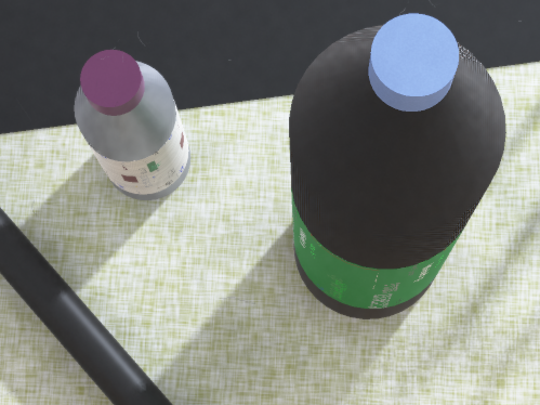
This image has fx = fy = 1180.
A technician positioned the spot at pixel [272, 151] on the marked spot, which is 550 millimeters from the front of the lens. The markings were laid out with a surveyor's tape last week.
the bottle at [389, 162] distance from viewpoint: 336 millimeters
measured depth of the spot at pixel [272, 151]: 550 millimeters
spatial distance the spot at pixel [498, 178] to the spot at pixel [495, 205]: 13 millimeters
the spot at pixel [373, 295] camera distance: 467 millimeters
